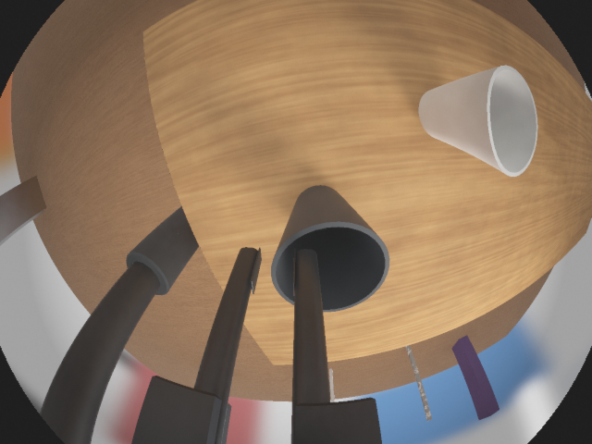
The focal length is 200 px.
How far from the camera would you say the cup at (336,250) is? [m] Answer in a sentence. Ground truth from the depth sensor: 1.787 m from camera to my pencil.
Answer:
The z-distance from the camera to the cup at (336,250) is 0.181 m.
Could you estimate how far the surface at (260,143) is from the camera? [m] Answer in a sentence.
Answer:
The distance from the camera to the surface at (260,143) is 0.177 m.
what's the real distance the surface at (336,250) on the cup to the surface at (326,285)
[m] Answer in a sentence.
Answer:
In the real scene, the surface at (336,250) on the cup and the surface at (326,285) are separated by 0.04 m, point to point.
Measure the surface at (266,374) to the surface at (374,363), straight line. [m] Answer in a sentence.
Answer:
As the crow flies, the surface at (266,374) to the surface at (374,363) is 1.385 m.
